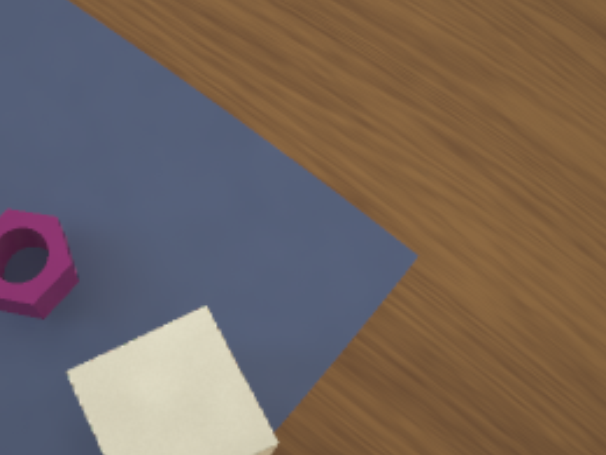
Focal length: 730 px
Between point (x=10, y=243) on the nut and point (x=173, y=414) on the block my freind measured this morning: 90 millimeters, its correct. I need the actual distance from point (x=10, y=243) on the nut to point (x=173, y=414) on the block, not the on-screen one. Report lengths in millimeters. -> 90 millimeters.
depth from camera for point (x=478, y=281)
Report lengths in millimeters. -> 247 millimeters.
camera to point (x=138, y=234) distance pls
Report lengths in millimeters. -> 239 millimeters.
